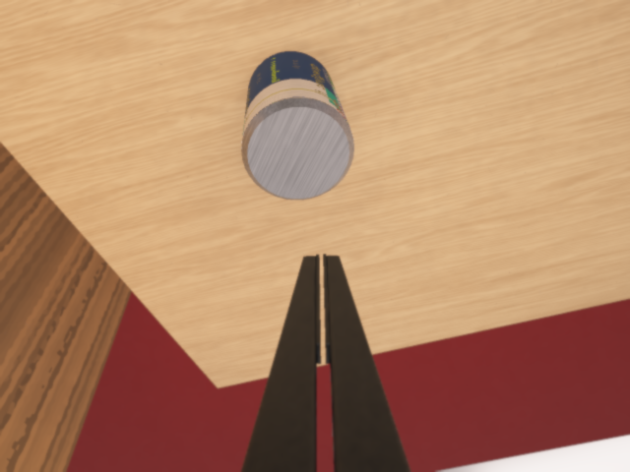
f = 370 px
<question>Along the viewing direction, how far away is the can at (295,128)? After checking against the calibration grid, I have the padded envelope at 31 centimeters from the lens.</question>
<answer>23 centimeters</answer>
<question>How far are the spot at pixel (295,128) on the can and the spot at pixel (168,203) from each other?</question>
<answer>21 centimeters</answer>
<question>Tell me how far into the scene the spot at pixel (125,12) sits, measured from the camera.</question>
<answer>28 centimeters</answer>
